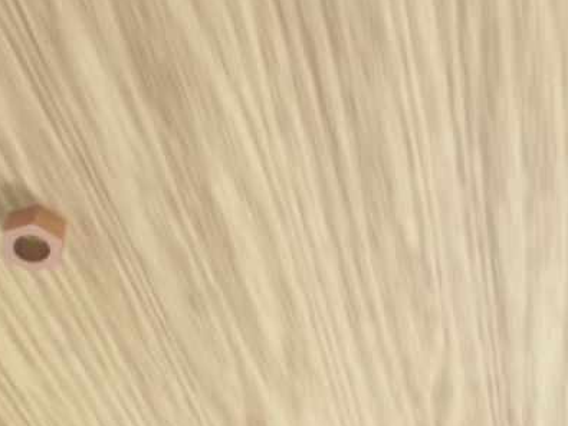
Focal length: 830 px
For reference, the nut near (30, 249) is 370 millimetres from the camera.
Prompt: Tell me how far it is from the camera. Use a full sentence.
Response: The camera is separated from the nut near (30, 249) by 370 millimetres.

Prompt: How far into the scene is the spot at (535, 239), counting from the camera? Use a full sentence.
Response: The range from the camera to the spot at (535, 239) is 392 millimetres.

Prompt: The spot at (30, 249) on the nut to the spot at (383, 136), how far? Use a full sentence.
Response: As the crow flies, the spot at (30, 249) on the nut to the spot at (383, 136) is 166 millimetres.

